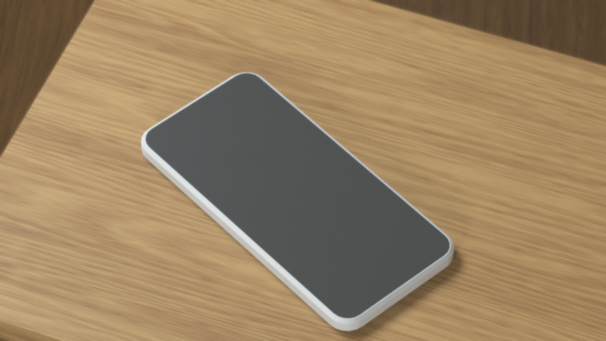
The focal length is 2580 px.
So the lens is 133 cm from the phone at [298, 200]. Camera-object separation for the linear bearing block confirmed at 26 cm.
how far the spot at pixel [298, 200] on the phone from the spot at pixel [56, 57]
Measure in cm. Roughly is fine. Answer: around 237 cm
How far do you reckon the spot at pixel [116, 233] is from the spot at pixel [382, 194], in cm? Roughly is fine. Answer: around 14 cm
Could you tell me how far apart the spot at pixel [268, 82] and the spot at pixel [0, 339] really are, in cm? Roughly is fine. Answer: around 200 cm
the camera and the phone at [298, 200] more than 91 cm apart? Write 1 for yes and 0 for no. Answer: 1
